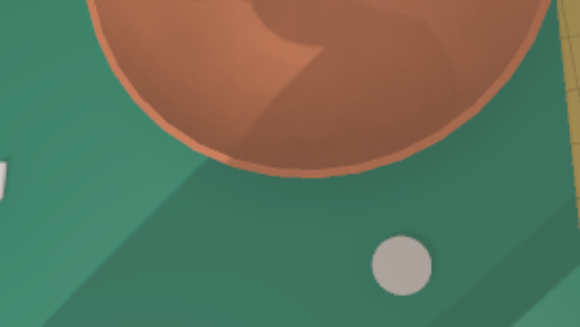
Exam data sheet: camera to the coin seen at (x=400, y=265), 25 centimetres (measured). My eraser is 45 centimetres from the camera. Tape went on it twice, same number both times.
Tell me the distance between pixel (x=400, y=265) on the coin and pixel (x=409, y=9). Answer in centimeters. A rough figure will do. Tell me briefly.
Measured in 3D, the distance from pixel (x=400, y=265) on the coin to pixel (x=409, y=9) is 8 centimetres.
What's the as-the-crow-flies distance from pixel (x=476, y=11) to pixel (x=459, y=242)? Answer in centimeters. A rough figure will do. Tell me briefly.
A straight line from pixel (x=476, y=11) to pixel (x=459, y=242) would be 7 centimetres long.
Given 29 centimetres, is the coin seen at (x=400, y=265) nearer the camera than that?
yes
